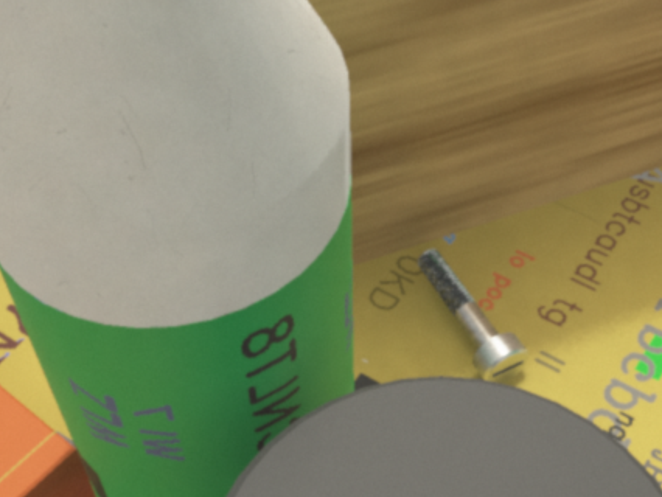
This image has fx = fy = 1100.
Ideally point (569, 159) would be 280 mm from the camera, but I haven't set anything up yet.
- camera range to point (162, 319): 180 mm
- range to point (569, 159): 353 mm
